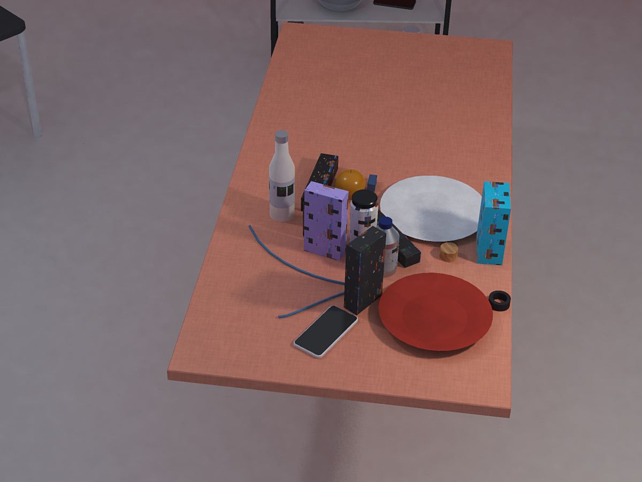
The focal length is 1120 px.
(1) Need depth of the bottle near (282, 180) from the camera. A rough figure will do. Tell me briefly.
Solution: Roughly 258 cm.
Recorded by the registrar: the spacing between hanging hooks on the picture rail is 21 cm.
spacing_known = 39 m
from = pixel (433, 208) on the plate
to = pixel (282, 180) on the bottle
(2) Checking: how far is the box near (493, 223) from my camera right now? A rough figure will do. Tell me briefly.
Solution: The camera is 248 cm from the box near (493, 223).
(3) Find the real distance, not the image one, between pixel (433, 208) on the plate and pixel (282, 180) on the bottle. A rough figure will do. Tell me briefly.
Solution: About 39 cm, going by the photo. Is 39 m a typo?
